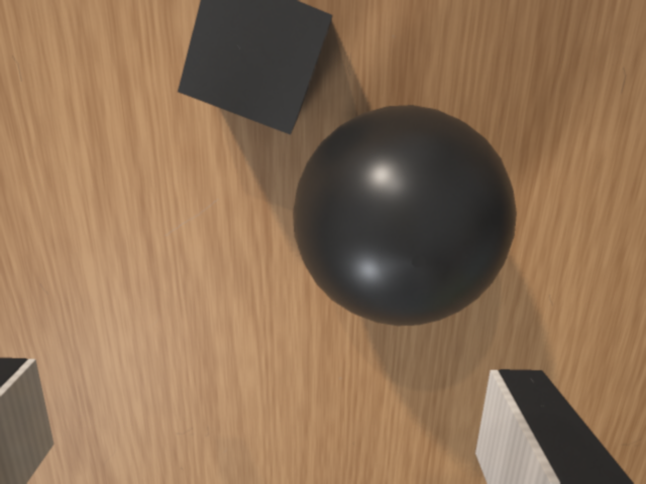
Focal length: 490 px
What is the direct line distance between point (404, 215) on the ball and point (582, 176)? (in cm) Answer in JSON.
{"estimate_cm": 8.5}

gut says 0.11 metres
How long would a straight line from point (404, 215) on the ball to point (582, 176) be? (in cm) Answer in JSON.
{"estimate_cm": 8.5}

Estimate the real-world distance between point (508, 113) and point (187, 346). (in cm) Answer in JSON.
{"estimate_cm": 13.4}

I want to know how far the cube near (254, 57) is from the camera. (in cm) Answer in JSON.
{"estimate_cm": 11.4}

